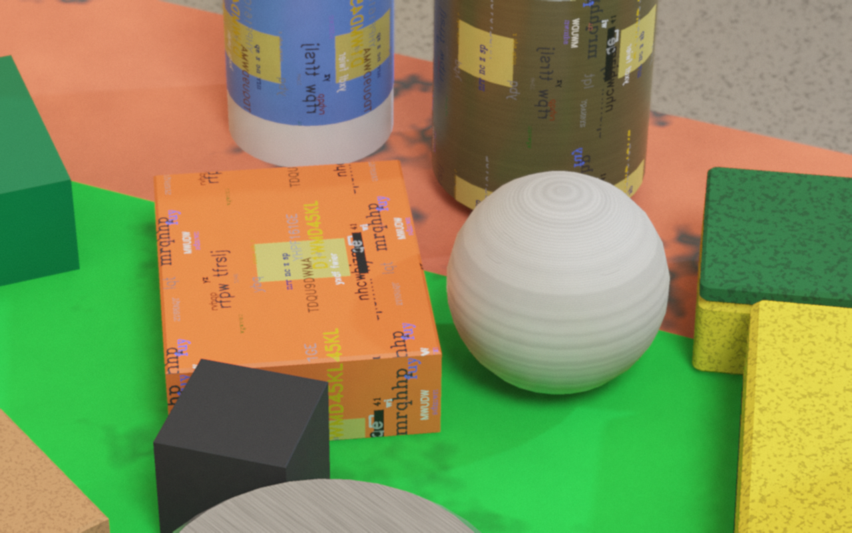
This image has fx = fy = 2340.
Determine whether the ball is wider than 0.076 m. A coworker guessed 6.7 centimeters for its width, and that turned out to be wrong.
no
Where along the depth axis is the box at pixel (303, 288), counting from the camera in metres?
The box at pixel (303, 288) has a depth from the camera of 0.596 m.
